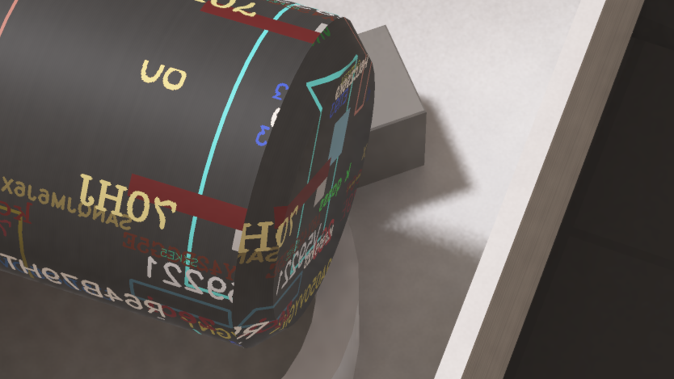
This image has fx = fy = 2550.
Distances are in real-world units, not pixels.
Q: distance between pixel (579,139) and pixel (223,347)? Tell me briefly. 9.1cm or so.
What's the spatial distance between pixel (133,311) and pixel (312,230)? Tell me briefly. Estimated: 4cm.
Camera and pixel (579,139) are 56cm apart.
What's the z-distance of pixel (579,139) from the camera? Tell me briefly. It's 56cm away.
